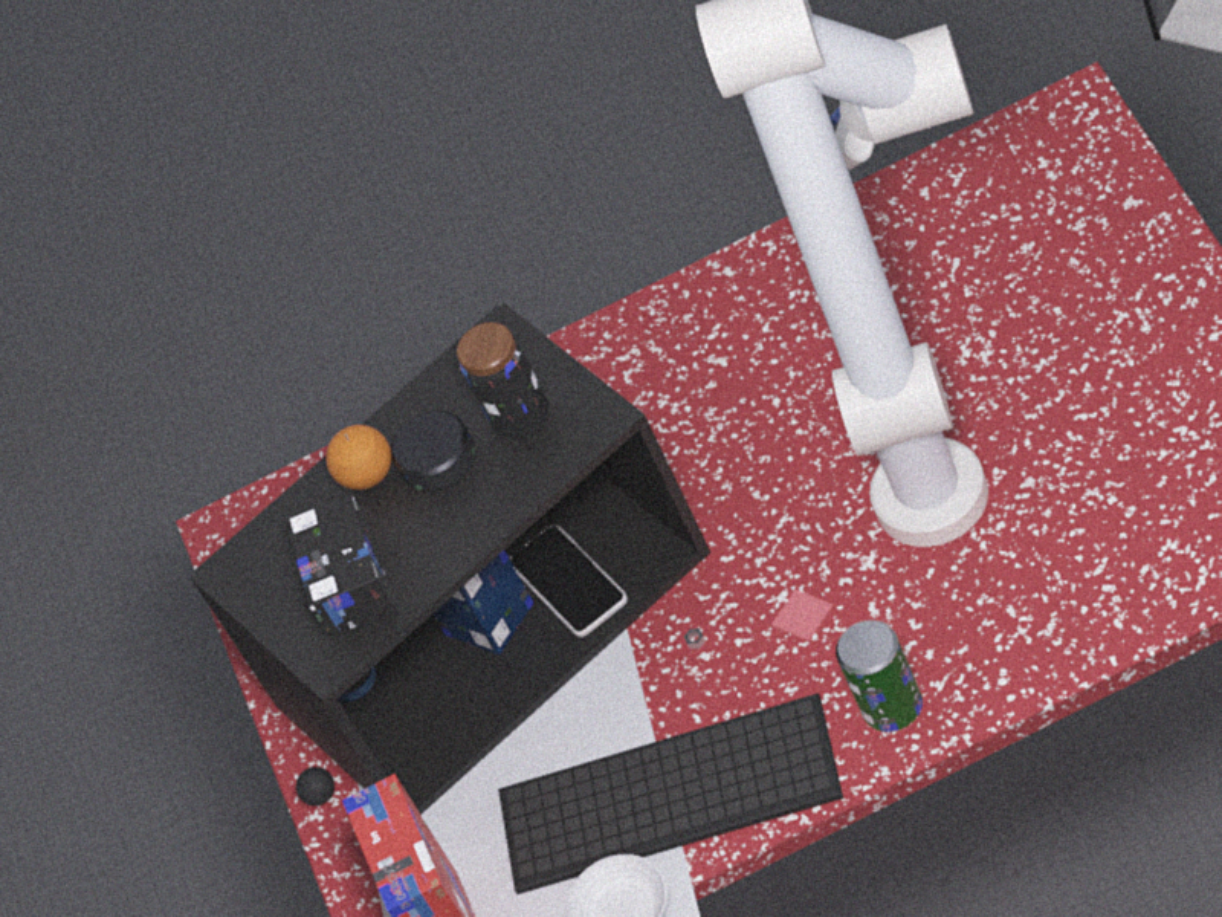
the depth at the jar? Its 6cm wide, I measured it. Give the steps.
Real span = 6.0 cm (as stated)
Opposite edges: (475, 394), (528, 367)
Apparent span = √((528 − 475)² + (394 − 367)²) = 59 px
Focal length ≈ 4030 px
Distance = focal length × real span / apparent span = 4030 × 6.0 / 59 = 409.8 cm
